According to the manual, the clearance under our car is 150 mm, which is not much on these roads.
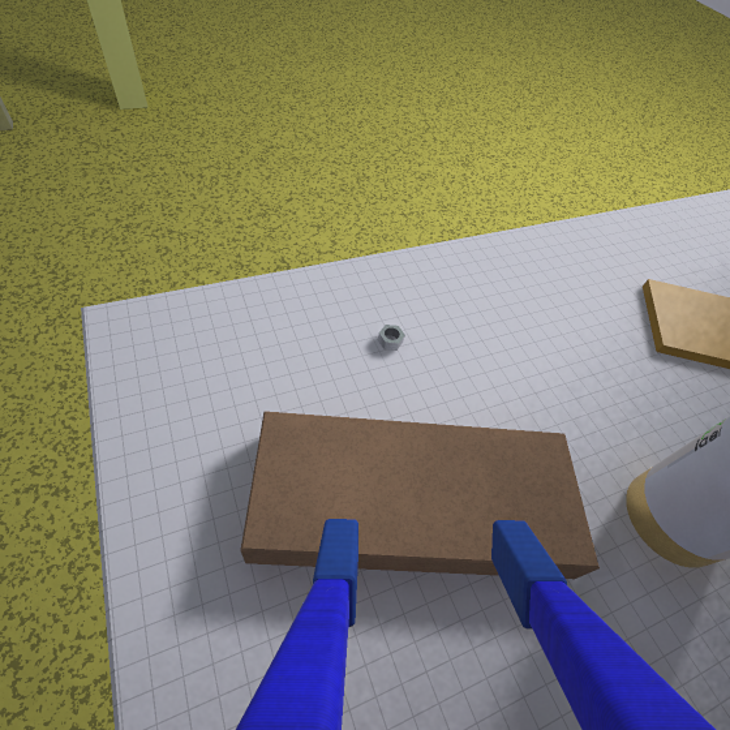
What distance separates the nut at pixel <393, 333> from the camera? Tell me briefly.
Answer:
Depth: 265 mm.
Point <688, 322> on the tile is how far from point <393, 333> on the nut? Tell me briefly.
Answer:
Somewhere around 190 mm.
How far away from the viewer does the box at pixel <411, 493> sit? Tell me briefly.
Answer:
Close to 191 mm.
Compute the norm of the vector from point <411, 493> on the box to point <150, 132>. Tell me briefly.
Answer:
Somewhere around 2233 mm.
